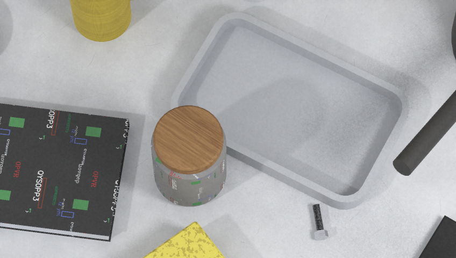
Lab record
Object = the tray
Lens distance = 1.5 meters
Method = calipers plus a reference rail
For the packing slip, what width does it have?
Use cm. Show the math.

Depth = 150.0 cm (given)
Edge pixels: (258, 169), (319, 49)
Size in pixels = sqrt((319 - 258)^2 + (169 - 49)^2) = 135 px
Focal length: about 1630 px
Real size = depth * size in pixels / focal length = 150.0 * 135 / 1630 = 12.4 cm
